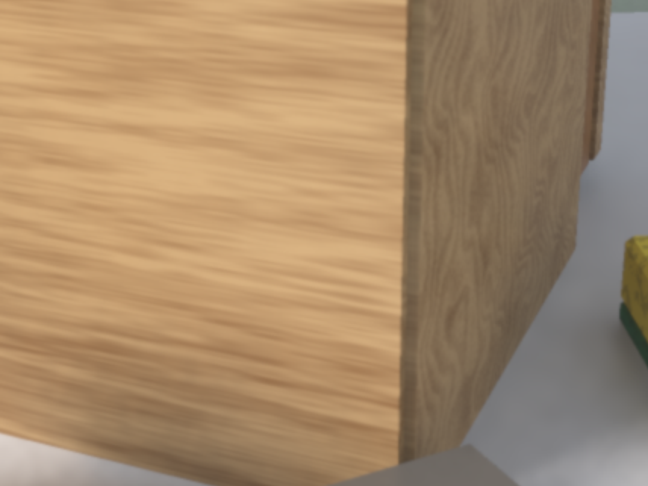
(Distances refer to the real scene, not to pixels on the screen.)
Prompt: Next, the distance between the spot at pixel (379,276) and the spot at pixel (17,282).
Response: Roughly 9.3 centimeters

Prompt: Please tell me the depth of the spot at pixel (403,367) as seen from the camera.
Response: Roughly 29.4 centimeters

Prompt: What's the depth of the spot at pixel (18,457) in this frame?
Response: Roughly 33.5 centimeters

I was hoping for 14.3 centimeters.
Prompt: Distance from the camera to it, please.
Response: Roughly 33.5 centimeters

